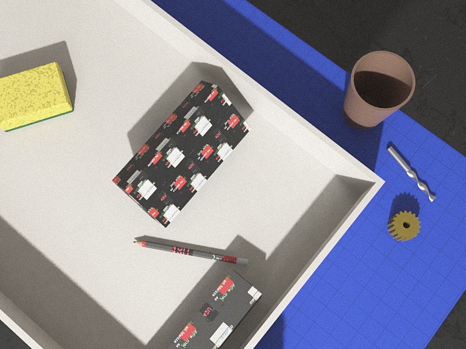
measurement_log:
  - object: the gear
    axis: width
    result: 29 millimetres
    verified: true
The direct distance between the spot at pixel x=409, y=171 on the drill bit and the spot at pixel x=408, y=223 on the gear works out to 57 millimetres.
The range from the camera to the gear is 612 millimetres.
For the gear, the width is 29 millimetres.
